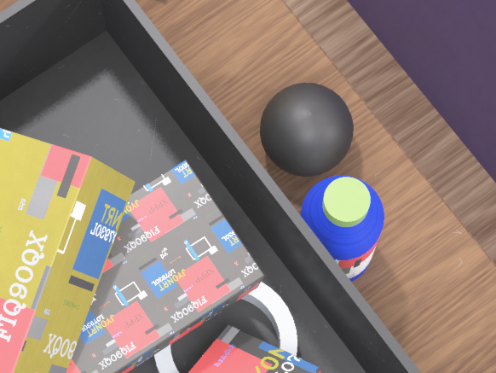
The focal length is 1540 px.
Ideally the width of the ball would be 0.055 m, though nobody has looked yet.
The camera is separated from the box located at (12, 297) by 0.913 m.
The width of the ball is 0.065 m.
